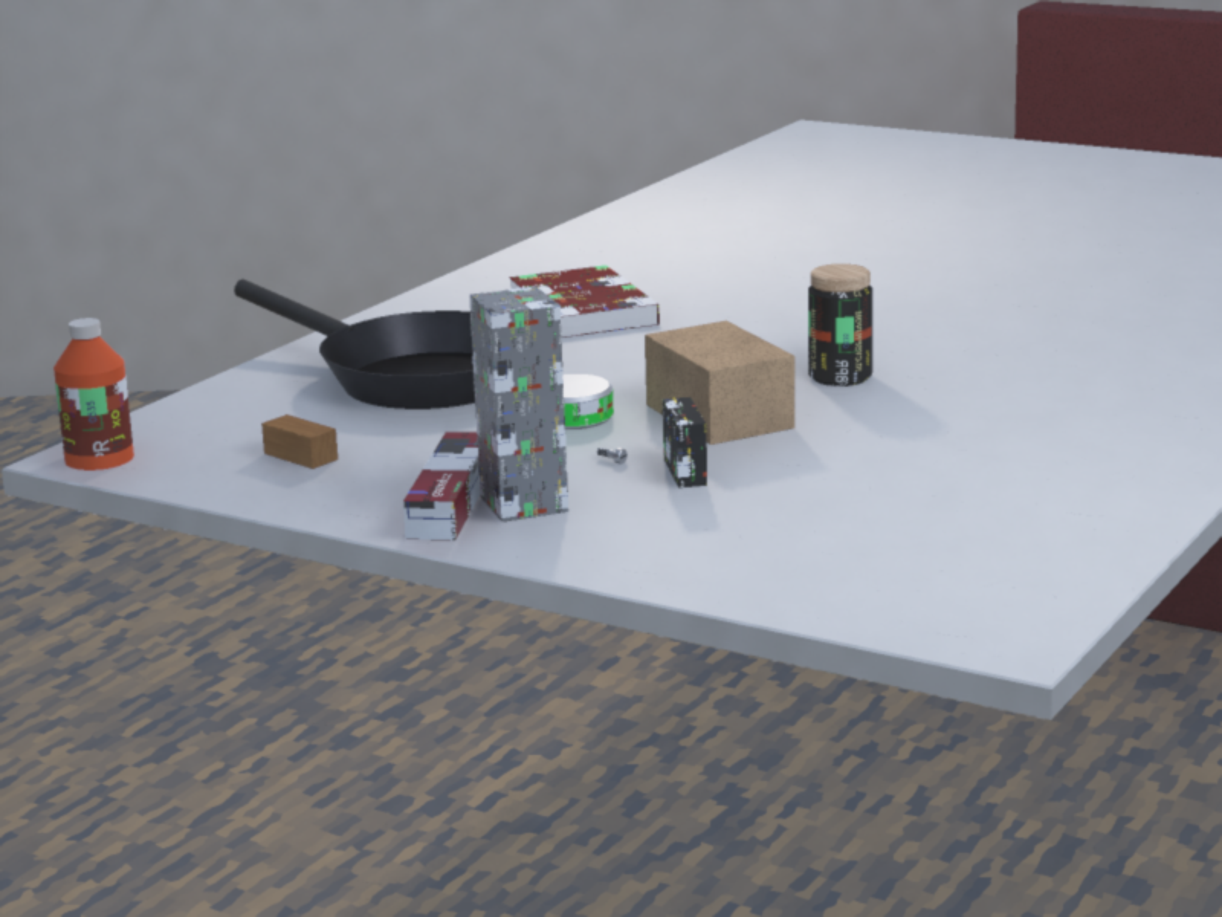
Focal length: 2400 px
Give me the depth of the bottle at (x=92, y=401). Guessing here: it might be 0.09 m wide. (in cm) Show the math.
Real span ≈ 6.7 cm
Endpoints: (57, 398), (125, 390)
Span in pixels = √((125 - 57)² + (398 - 390)²) = 68 px
Distance = focal length · real span / span in pixels = 2400 · 6.7 / 68 = 236.5 cm
